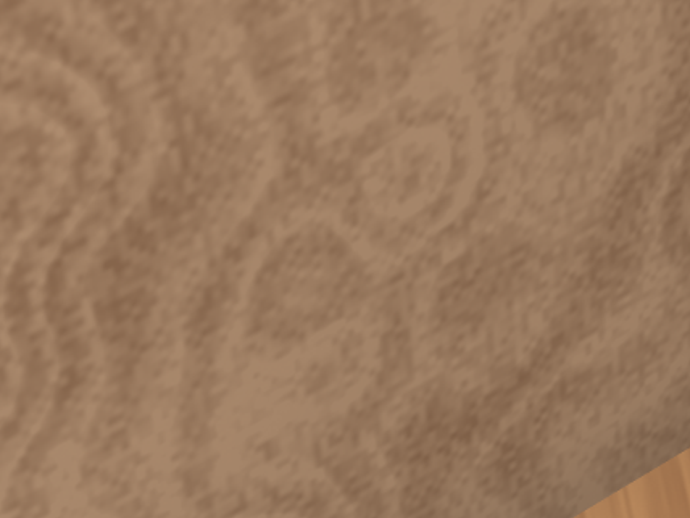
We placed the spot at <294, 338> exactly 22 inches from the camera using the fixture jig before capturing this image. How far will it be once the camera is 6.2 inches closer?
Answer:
15.8 inches
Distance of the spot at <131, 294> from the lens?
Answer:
around 20.5 inches
